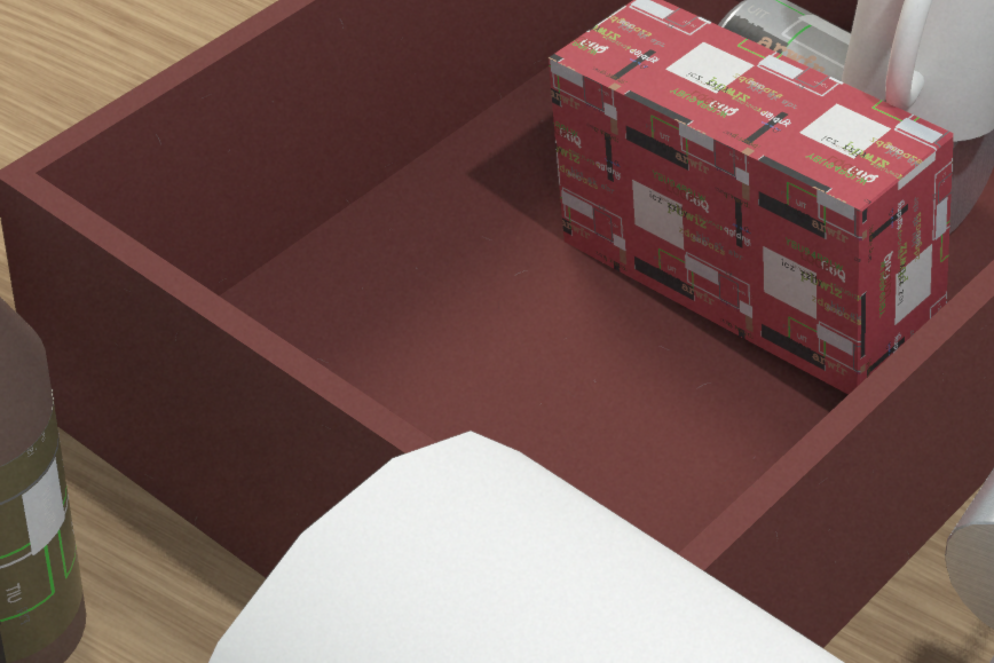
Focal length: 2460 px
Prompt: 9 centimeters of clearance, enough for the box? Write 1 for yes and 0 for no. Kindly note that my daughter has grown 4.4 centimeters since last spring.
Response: 0.

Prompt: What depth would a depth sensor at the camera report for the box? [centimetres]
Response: About 93 centimeters.

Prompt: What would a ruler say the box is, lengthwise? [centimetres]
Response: About 17 centimeters.

